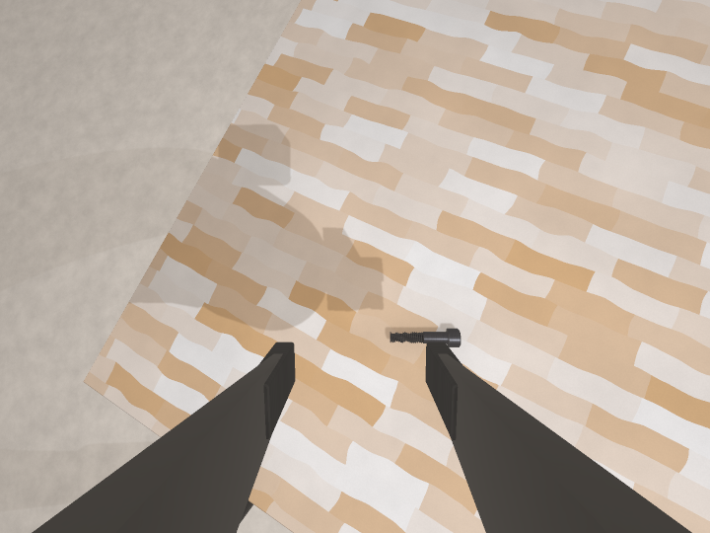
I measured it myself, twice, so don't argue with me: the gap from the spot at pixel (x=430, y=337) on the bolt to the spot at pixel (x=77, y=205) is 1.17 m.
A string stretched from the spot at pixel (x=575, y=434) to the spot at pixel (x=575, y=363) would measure 0.04 m.
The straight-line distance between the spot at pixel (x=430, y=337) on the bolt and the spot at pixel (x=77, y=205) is 1.17 m.
